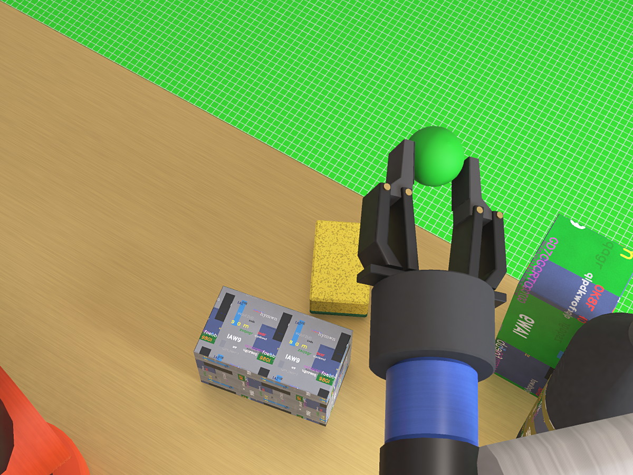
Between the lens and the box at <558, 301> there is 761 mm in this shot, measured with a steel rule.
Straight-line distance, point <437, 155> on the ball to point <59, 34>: 576 mm.
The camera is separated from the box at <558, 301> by 761 mm.
